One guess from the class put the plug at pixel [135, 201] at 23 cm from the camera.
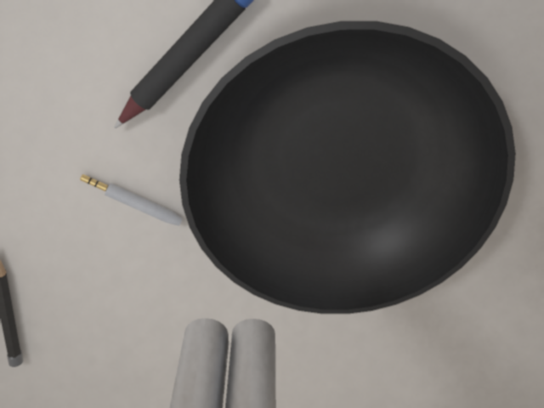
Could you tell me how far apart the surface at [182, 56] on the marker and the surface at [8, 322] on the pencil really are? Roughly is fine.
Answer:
Approximately 20 cm.
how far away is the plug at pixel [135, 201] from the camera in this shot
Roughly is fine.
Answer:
Approximately 26 cm.
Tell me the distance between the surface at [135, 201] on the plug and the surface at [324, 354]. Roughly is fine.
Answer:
Approximately 16 cm.
